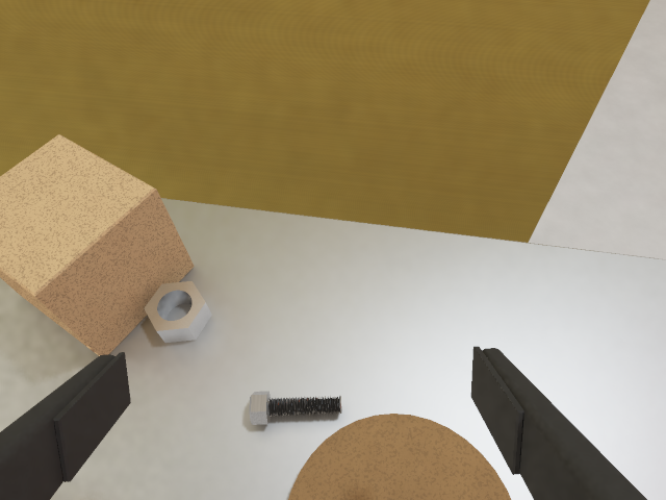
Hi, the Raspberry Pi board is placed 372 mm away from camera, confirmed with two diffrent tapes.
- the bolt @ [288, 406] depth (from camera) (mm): 210
